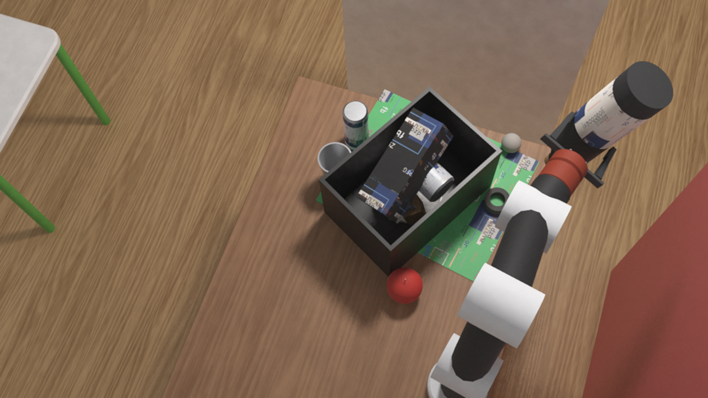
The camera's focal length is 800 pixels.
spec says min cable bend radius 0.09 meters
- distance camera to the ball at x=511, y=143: 1.71 meters.
